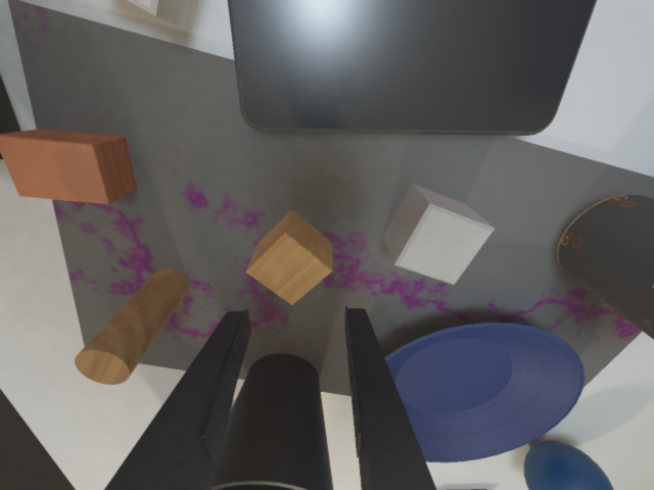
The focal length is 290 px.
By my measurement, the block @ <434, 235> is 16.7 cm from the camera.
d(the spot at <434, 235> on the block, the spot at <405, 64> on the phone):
9.4 cm.
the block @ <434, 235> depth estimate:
16.7 cm.
